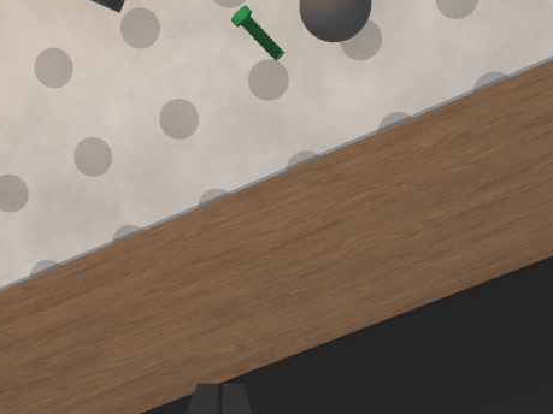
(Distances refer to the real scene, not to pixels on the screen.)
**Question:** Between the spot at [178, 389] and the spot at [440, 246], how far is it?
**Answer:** 508mm.

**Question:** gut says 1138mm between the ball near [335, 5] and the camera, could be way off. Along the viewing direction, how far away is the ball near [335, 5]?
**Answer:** 381mm.

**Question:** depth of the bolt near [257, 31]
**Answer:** 414mm.

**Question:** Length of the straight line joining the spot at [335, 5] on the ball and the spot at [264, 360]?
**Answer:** 914mm.

